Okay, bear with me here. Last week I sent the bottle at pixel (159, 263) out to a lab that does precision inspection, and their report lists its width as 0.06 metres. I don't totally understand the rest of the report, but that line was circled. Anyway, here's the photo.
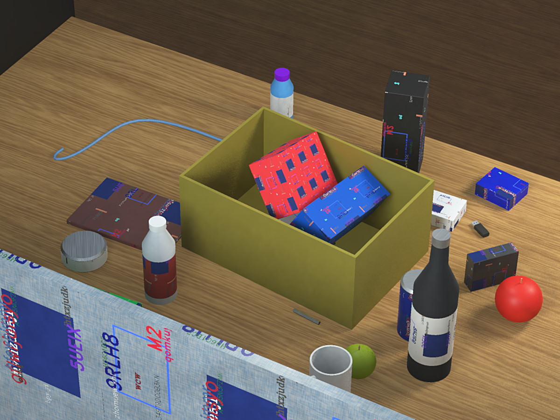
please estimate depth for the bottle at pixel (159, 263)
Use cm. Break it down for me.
Real size ≈ 6.0 cm (from the question)
Endpoints: (143, 261), (175, 259)
Size in the image = √((175 - 143)² + (261 - 259)²) = 32 px
Focal length ≈ 1660 px
Depth = focal length × real size / size in the image = 1660 × 6.0 / 32 = 311.2 cm
